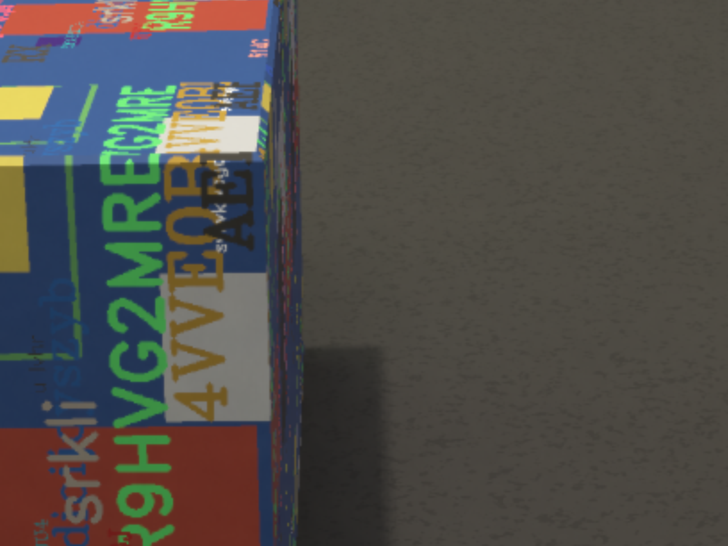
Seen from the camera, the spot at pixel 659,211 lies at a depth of 52.2 centimetres.
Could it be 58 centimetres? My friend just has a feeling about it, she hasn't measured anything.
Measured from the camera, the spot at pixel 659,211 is 52.2 centimetres away.
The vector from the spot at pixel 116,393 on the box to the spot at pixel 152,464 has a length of 0.9 centimetres.
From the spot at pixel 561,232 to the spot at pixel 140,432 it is 25.9 centimetres.
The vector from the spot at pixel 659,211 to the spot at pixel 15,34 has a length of 24.5 centimetres.
